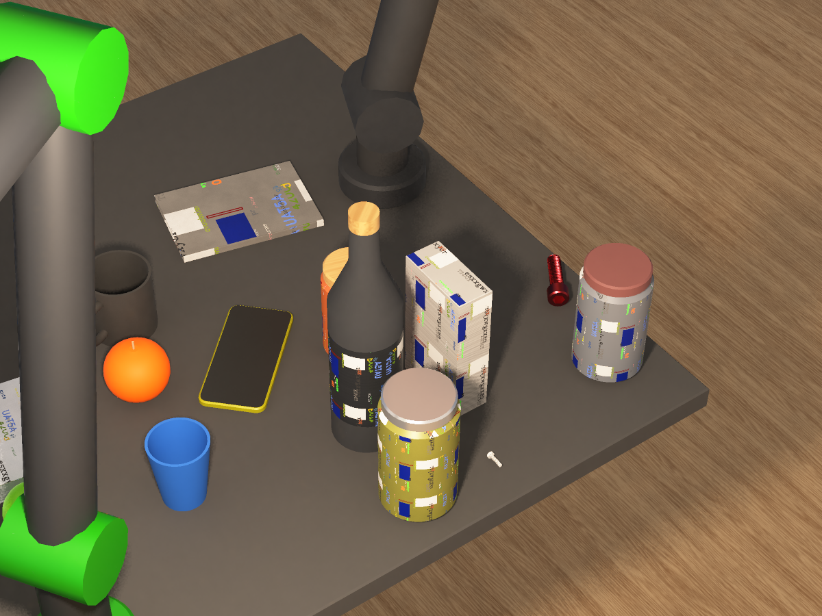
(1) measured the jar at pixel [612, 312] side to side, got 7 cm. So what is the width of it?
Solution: 7 cm
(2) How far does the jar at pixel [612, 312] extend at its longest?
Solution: 14 cm
